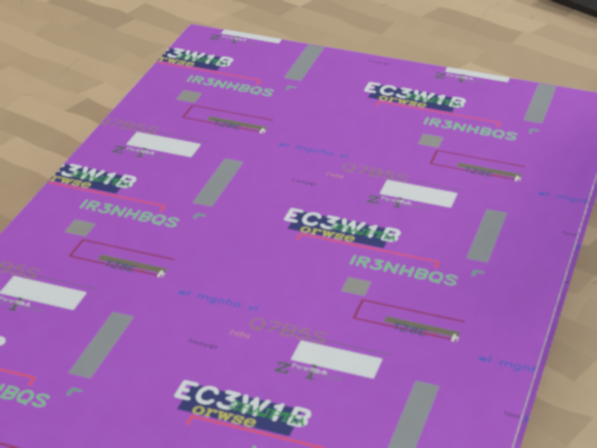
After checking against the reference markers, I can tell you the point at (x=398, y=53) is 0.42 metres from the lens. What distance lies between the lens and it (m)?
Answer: 0.42 metres.
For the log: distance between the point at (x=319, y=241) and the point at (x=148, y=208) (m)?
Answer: 0.04 metres.
